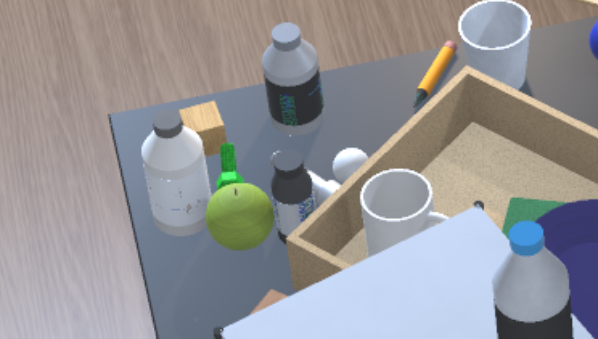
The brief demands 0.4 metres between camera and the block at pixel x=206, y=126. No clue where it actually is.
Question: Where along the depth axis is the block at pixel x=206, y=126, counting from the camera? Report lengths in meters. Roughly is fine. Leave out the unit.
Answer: 4.5

